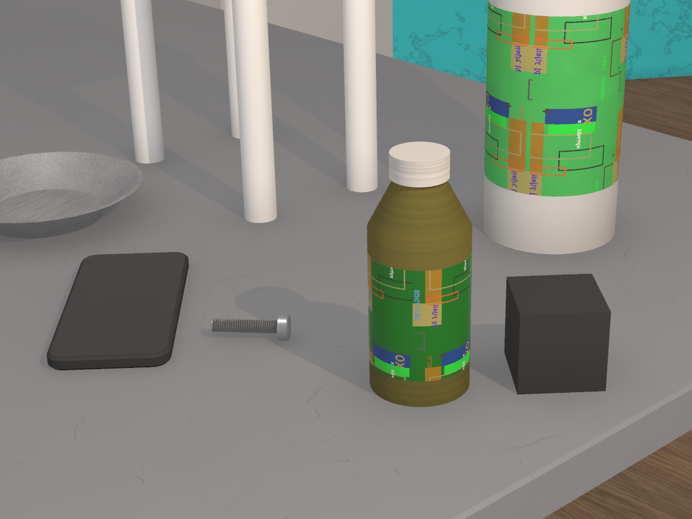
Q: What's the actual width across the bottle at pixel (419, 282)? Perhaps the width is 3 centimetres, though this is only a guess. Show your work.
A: Distance: about 65.3 cm
Edges: (367, 274), (471, 274)
Span in the image = 471 - 367 = 104 px
Focal length: about 1300 px
Real span = distance * span in the image / focal length = 65.3 * 104 / 1300 = 5.2 cm
